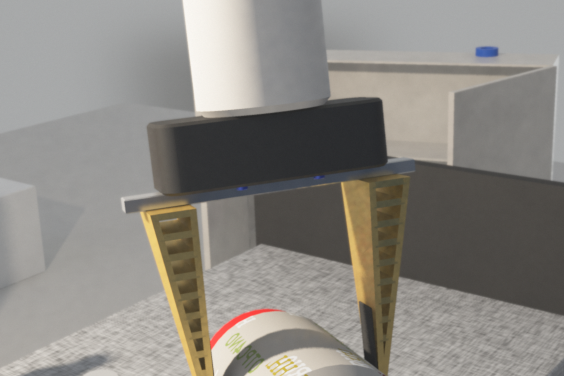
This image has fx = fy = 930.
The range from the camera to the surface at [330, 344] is 15.7 in.
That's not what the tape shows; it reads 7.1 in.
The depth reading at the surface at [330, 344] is 7.1 in.
